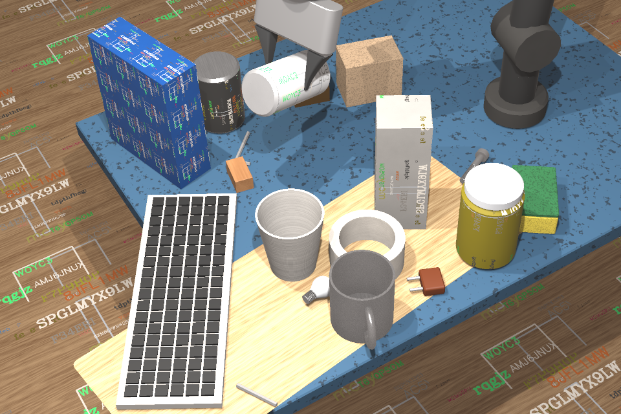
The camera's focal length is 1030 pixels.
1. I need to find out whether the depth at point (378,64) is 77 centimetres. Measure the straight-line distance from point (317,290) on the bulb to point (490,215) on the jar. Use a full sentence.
Measured point to point, point (317,290) on the bulb and point (490,215) on the jar are 24 centimetres apart.
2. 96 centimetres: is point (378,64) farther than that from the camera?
Yes
